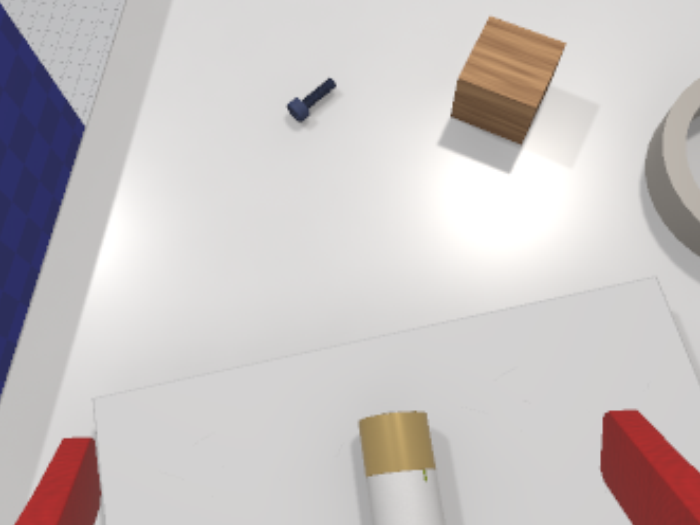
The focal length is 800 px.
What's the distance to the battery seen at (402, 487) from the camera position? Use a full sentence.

In camera coordinates, the battery seen at (402, 487) has a depth of 0.293 meters.

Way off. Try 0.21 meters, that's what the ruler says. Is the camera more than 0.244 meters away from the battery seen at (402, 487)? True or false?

false

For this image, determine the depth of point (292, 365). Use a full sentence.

The distance between the lens and point (292, 365) is 0.239 meters.

